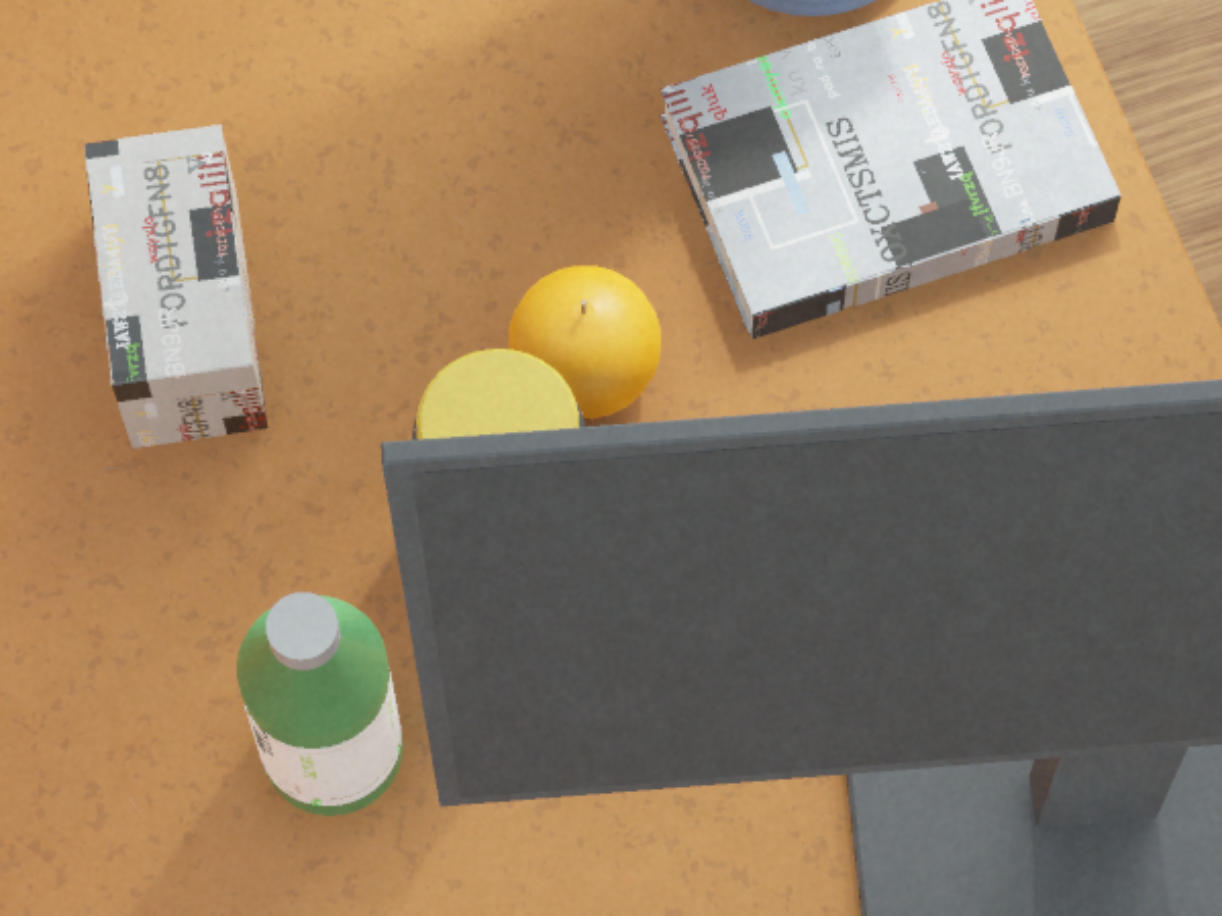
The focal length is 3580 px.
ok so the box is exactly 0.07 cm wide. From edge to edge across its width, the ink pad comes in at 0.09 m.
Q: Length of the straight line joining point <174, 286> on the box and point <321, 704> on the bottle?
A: Around 0.24 m.
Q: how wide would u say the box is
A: 0.07 cm can't be right. It looks like about 0.07 m.
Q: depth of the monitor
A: Around 1.35 m.
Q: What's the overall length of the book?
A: Around 0.19 m.
